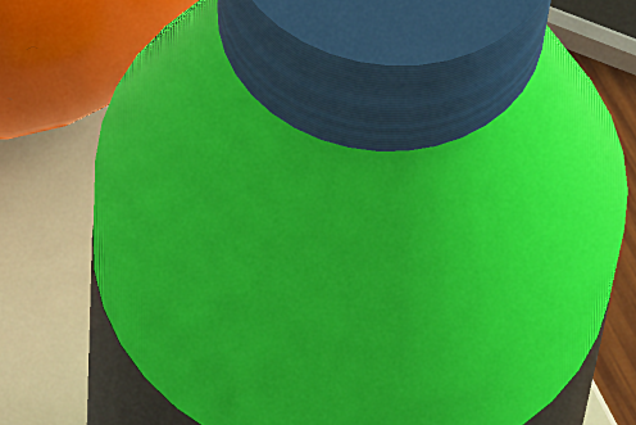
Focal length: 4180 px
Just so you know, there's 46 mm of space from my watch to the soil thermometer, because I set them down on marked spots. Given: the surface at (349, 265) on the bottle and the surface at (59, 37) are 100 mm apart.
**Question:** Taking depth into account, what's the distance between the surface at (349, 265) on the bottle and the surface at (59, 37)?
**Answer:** 100 mm

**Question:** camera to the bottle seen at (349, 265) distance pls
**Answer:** roughly 383 mm

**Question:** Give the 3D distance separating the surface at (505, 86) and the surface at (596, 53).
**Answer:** roughly 308 mm

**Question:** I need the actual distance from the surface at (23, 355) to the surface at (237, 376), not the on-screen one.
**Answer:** roughly 106 mm

